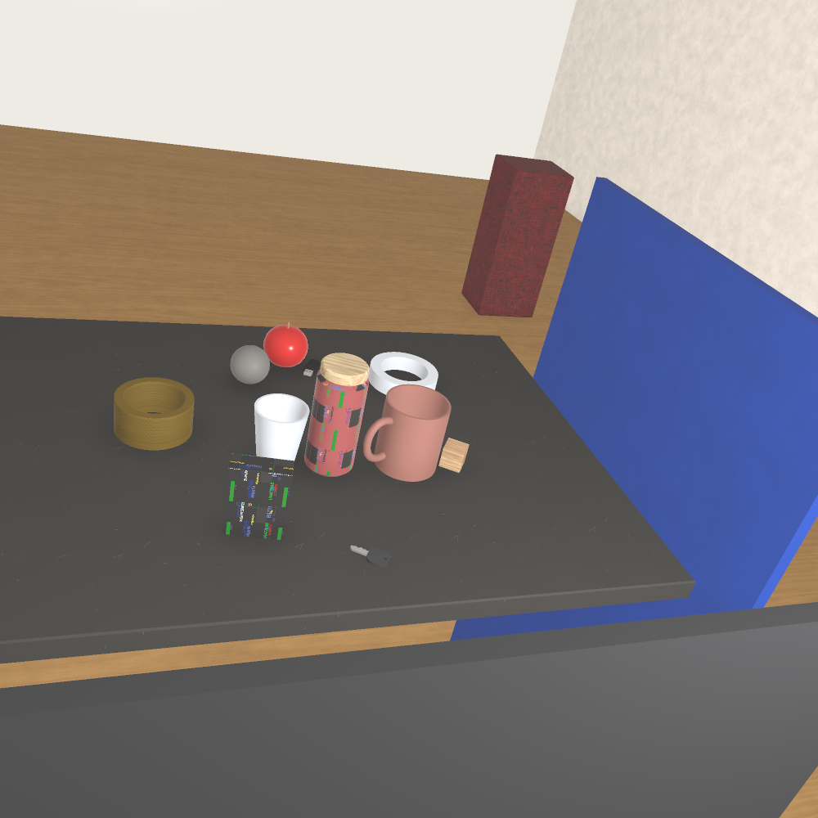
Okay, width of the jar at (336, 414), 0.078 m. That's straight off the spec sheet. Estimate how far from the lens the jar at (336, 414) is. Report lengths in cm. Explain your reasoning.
Actual size = 7.8 cm (your figure)
Endpoints: (311, 410), (361, 419)
Size in pixels = sqrt((361 - 311)^2 + (419 - 410)^2) = 51 px
Focal length ≈ 800 px
Depth = focal length * actual size / size in pixels = 800 * 7.8 / 51 = 122.4 cm
